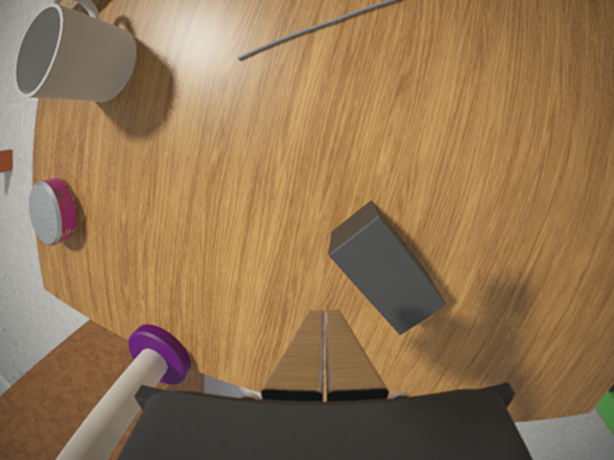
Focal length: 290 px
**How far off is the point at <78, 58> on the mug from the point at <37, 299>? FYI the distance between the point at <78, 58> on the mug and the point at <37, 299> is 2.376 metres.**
2.376 metres

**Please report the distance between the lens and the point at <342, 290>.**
0.265 metres

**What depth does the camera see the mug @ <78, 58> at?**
0.154 metres

